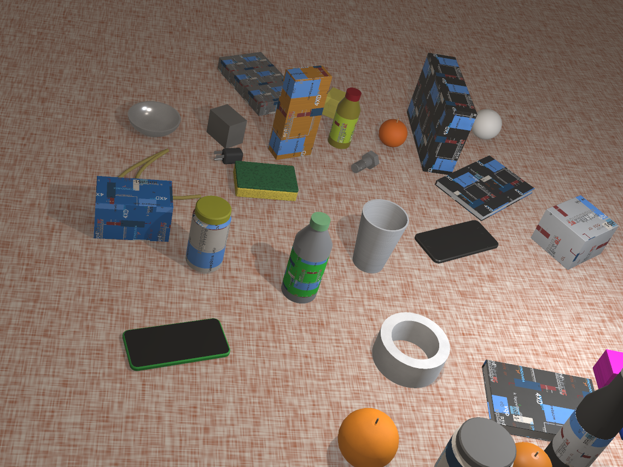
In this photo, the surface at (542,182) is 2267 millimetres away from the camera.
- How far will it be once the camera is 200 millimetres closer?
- 2067 millimetres
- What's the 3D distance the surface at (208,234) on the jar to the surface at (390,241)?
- 407 millimetres
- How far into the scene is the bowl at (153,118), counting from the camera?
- 2069 millimetres
